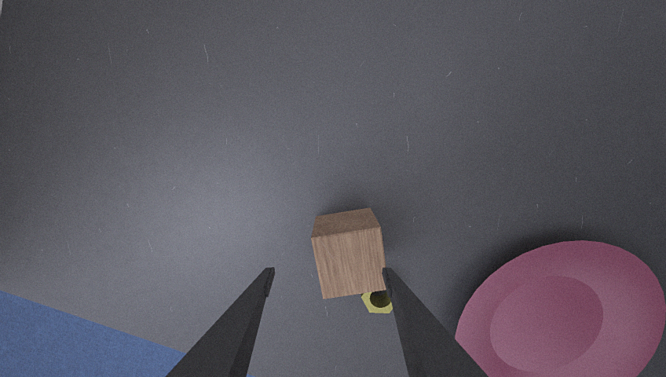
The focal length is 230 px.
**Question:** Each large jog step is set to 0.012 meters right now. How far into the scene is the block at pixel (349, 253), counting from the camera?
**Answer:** 0.171 meters

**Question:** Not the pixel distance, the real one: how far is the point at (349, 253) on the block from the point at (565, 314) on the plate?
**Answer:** 0.247 meters

